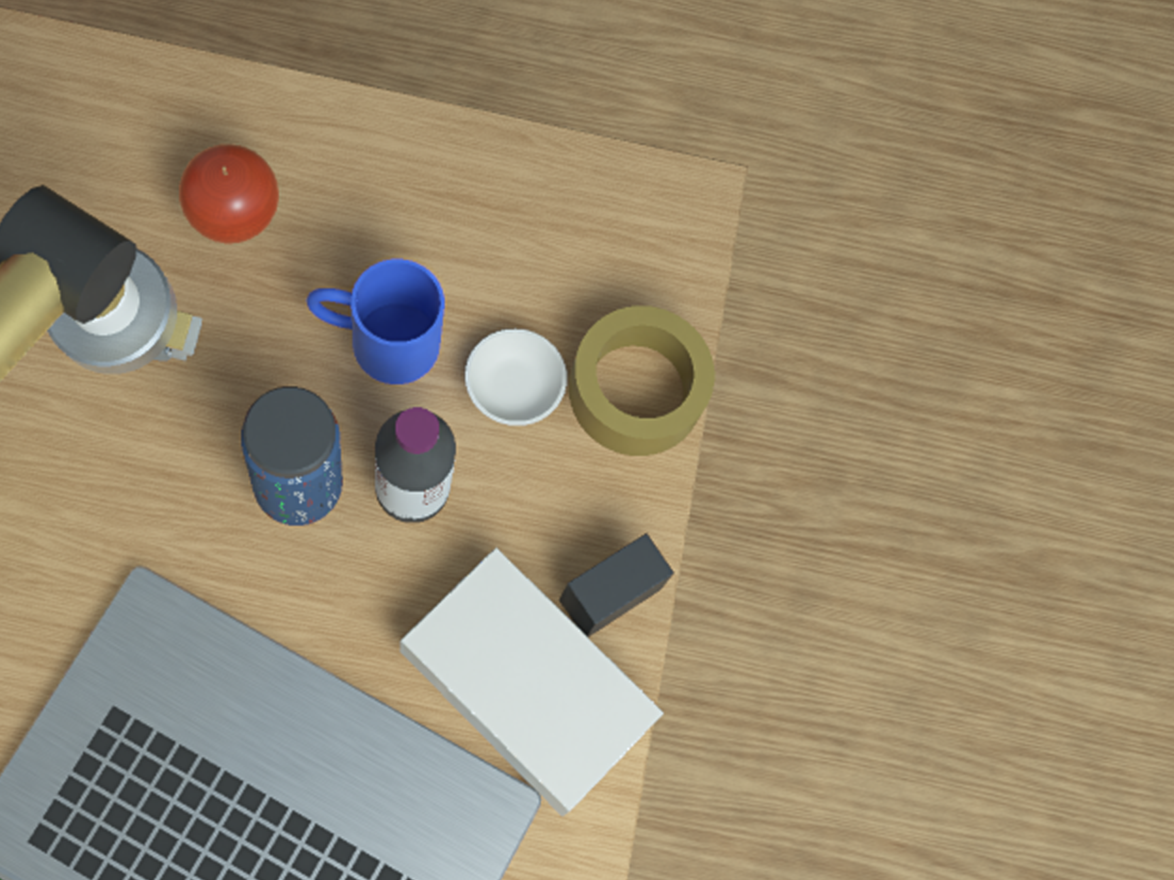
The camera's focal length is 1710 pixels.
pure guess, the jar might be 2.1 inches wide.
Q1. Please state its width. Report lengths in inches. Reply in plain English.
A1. About 2.5 inches across.

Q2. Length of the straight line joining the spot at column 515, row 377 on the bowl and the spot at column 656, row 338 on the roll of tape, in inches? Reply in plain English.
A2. The distance is about 4.6 inches.

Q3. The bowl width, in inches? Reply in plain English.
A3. 3.1 inches wide.

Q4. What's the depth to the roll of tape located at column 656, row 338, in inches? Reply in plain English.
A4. Maybe 53 inches.

